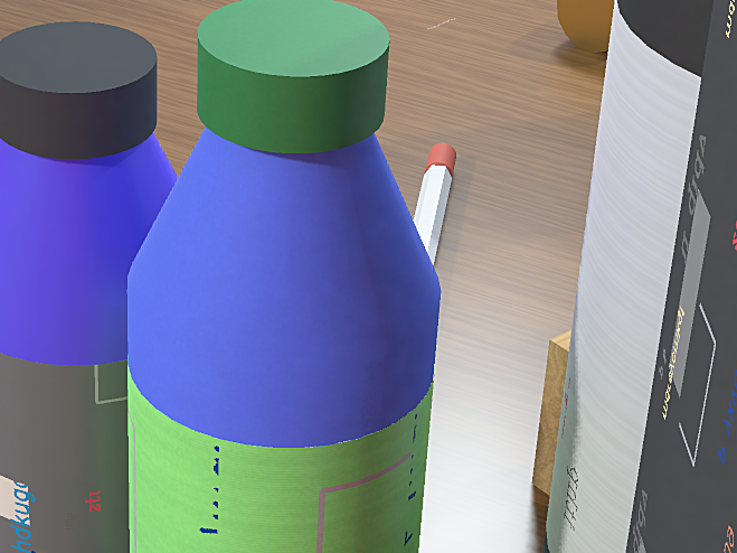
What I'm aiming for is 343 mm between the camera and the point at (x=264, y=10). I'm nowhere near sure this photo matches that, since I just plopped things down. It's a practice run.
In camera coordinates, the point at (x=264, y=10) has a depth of 322 mm.
